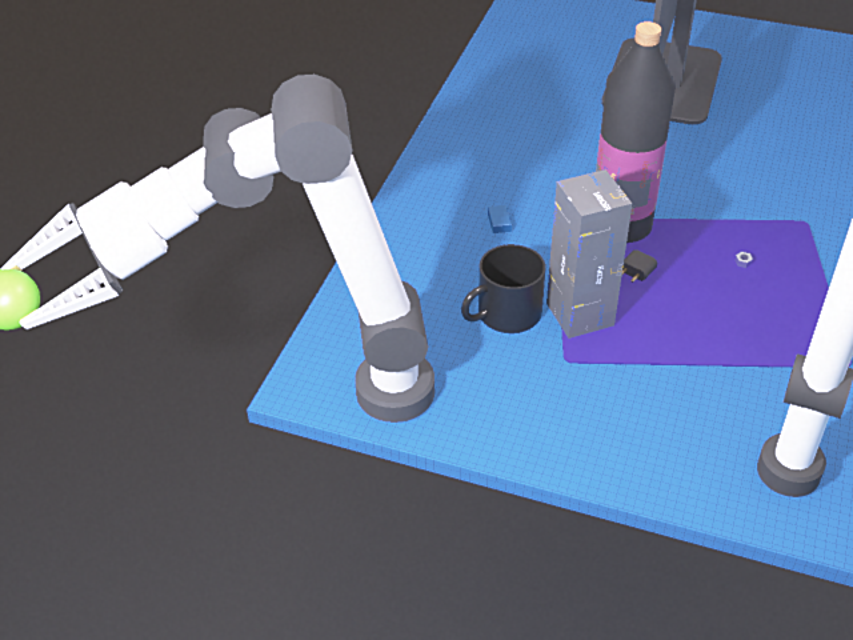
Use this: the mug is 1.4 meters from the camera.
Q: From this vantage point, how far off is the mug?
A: 1.4 meters.
